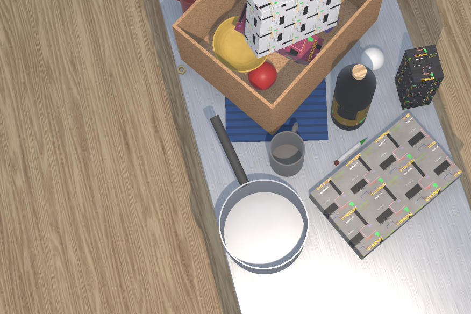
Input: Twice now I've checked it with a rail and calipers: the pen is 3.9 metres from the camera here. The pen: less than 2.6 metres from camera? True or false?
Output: False.
